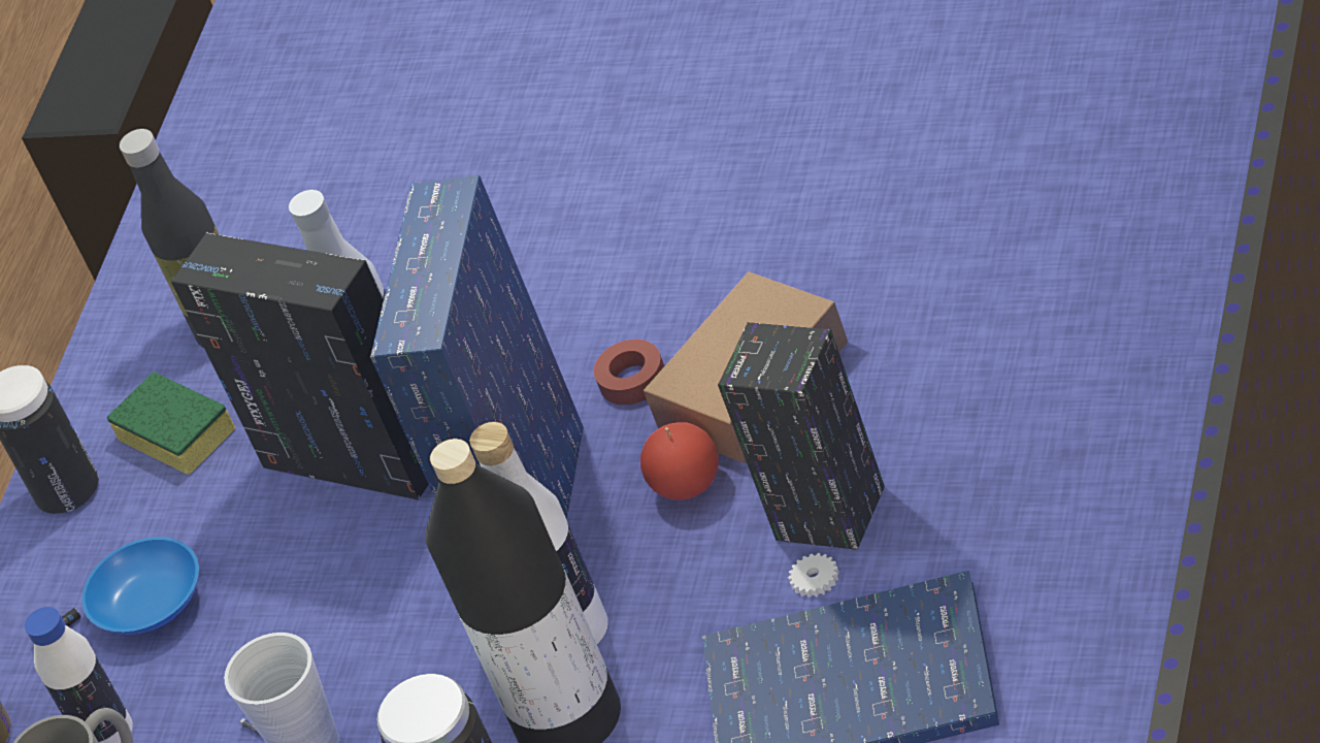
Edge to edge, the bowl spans 0.3 ft.
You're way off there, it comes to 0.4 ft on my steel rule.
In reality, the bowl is 0.4 ft wide.
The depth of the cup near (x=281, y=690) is 12.7 ft.
